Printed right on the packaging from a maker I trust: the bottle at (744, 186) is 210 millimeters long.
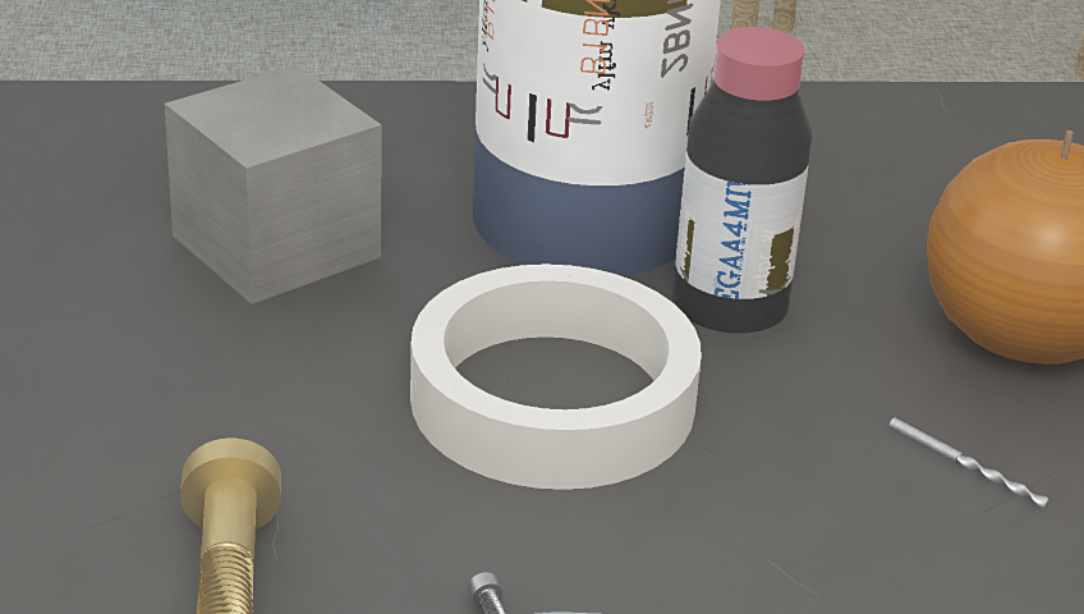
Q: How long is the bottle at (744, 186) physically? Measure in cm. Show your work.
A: True size = 21.0 cm (given)
Answer: 21.0 cm
